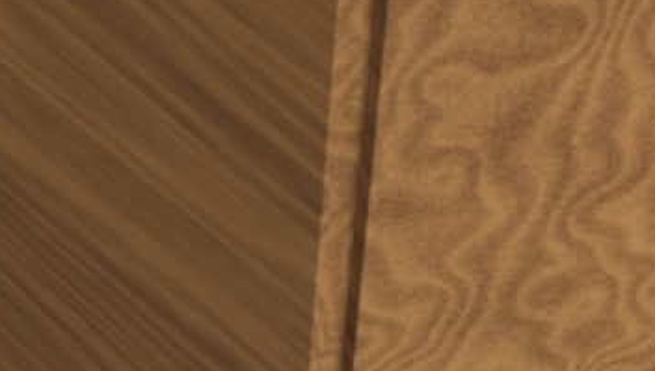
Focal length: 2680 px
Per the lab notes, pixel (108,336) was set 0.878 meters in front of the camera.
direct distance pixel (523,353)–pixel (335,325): 0.065 meters
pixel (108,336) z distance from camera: 0.878 meters
